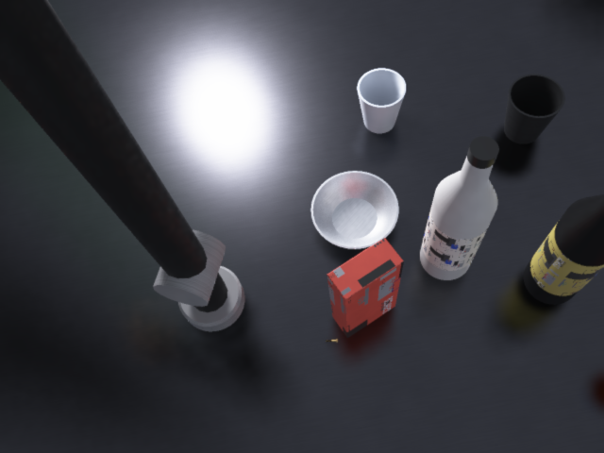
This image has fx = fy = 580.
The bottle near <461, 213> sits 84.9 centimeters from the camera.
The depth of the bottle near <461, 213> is 84.9 centimeters.
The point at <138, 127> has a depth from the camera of 127.7 centimeters.
